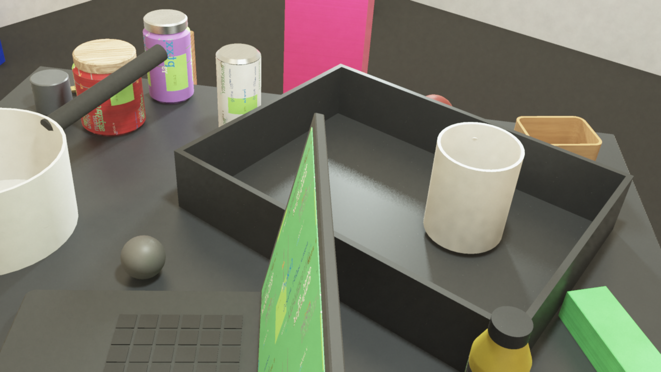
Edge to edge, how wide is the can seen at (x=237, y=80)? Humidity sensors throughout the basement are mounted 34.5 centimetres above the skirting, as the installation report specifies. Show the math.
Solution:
Distance ≈ 79.8 cm
Opposite edges: (217, 85), (260, 83)
Size in the image = √((260 − 217)² + (85 − 83)²) = 43 px
Focal length ≈ 670 px
Real size = distance × size in the image ÷ focal length = 79.8 × 43 ÷ 670 = 5.1 cm
